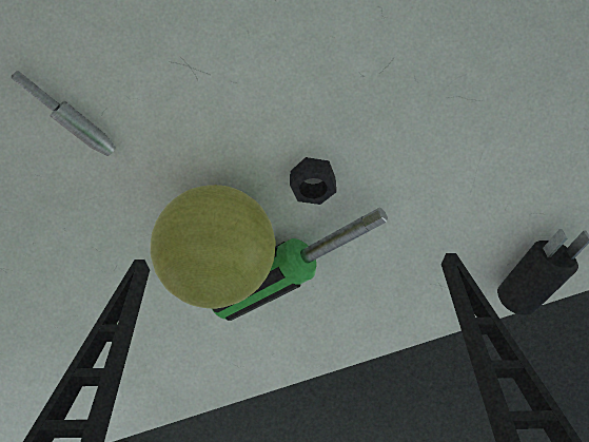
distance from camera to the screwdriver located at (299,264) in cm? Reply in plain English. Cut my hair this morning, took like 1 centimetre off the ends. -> Somewhere near 20.9 centimeters.
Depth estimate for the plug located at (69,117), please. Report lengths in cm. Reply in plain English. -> About 16 centimeters.
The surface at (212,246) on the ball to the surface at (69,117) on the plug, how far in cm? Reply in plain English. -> They're about 7.8 centimeters apart.
